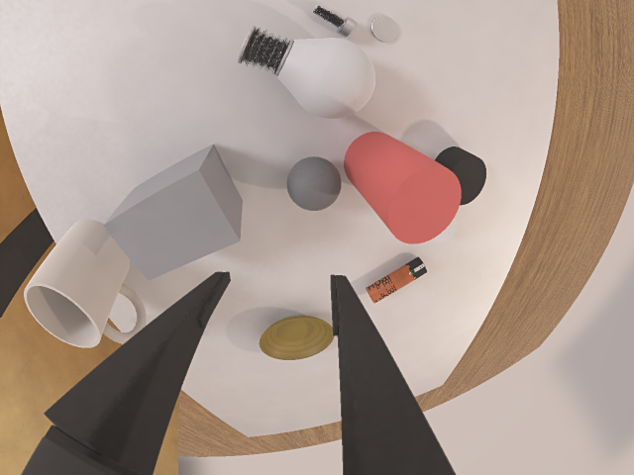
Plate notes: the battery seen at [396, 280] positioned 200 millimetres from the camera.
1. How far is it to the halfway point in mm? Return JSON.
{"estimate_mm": 100}
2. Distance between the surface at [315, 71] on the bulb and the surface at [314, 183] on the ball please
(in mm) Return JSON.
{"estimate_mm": 52}
